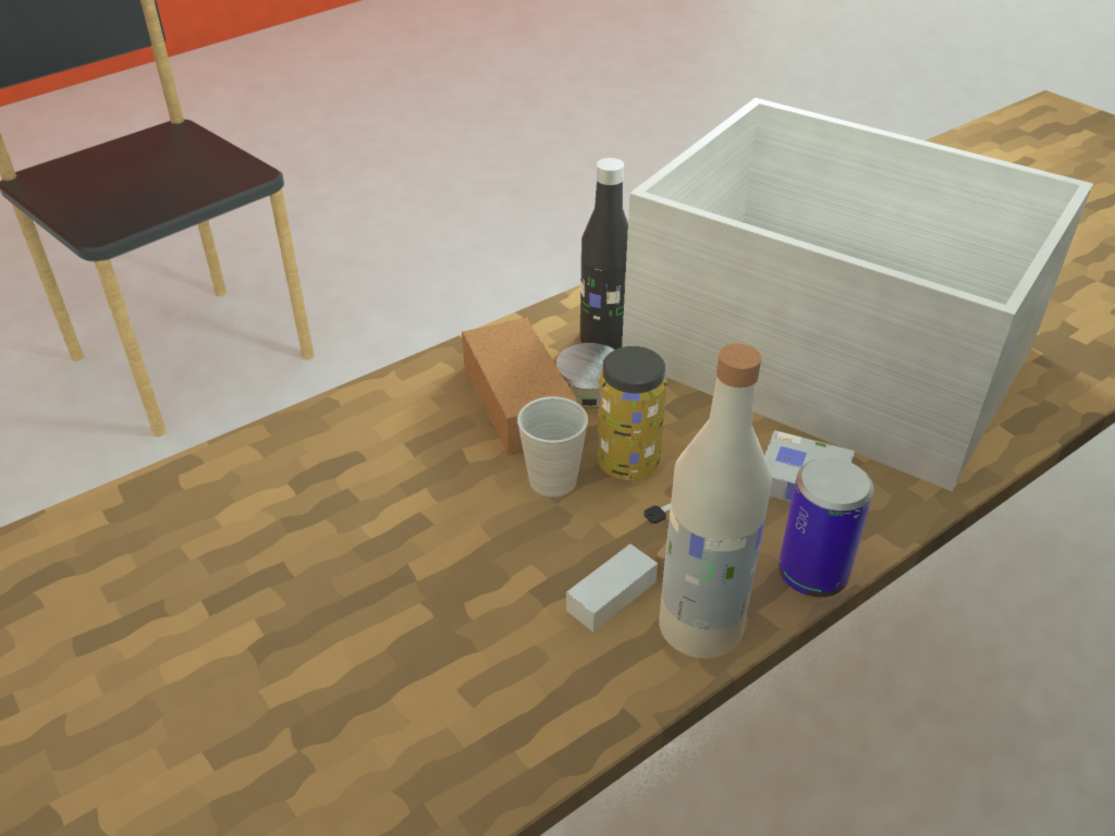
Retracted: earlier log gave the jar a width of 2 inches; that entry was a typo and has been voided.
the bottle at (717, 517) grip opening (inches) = 2.9
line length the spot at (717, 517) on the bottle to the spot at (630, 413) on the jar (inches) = 9.3
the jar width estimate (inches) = 2.5
